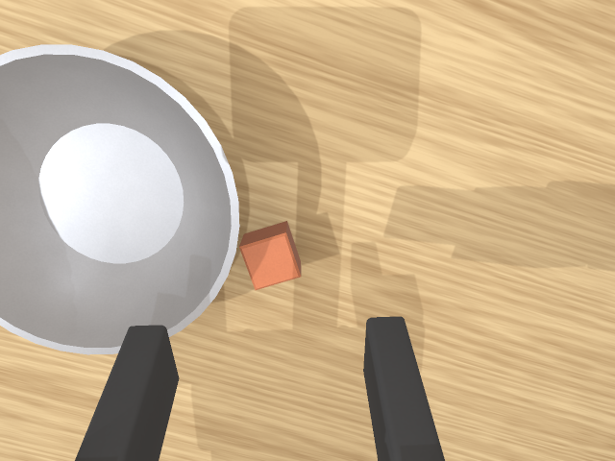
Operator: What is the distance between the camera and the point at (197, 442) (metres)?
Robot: 0.239
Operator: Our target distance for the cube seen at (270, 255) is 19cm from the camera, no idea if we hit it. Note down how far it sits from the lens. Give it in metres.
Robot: 0.191
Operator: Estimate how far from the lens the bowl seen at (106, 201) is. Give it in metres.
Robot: 0.2
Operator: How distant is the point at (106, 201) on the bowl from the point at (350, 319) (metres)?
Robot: 0.12
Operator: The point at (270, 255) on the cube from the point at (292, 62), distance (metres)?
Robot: 0.078
